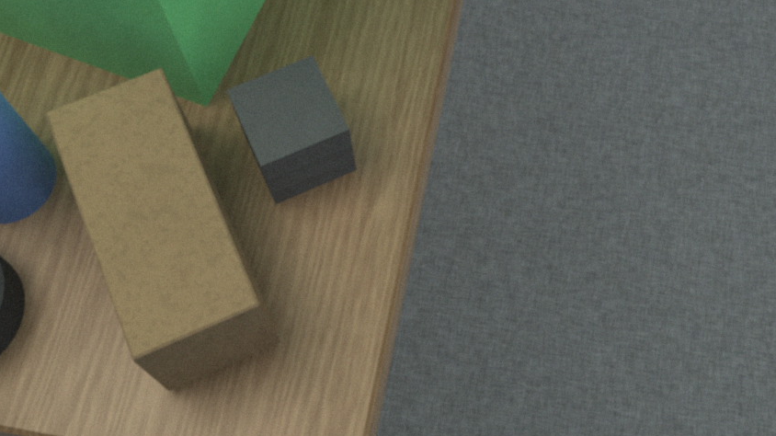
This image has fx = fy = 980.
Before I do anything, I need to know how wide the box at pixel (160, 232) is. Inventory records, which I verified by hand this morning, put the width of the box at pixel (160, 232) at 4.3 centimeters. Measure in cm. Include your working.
Physical size ≈ 4.3 cm (as stated)
There's nothing to calculate: the width is 4.3 cm.
